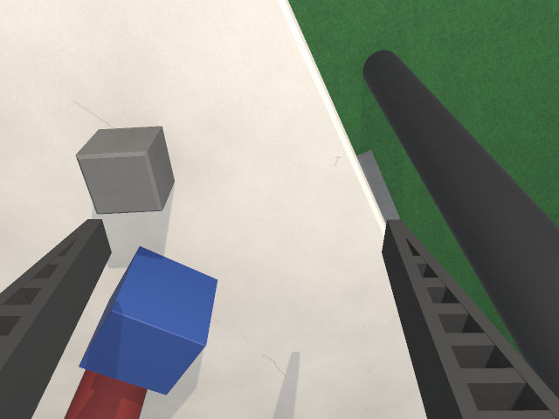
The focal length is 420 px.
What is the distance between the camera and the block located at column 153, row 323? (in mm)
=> The distance between the lens and the block located at column 153, row 323 is 168 millimeters.
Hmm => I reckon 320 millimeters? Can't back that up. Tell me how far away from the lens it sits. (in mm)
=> The block located at column 153, row 323 sits 168 millimeters from the camera.
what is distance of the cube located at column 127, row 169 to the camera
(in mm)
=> The distance from the camera to the cube located at column 127, row 169 is 147 millimeters.
